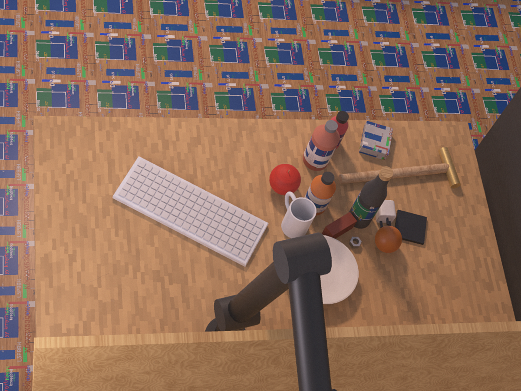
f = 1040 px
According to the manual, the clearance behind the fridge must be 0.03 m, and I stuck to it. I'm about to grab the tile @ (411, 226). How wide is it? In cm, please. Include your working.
Distance ≈ 260.5 cm
Edge pixels: (395, 223), (425, 231)
Size in the image = √((425 − 395)² + (231 − 223)²) = 31 px
Real size = distance × size in the image / focal length = 260.5 × 31 / 1040 = 7.8 cm
